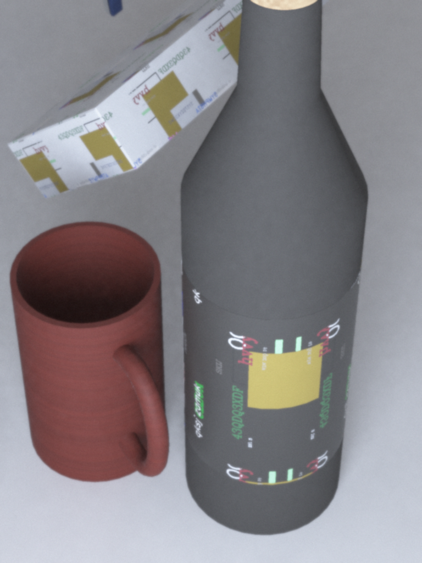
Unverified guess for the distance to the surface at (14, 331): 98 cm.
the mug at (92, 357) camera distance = 66 cm.
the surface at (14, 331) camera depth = 80 cm.
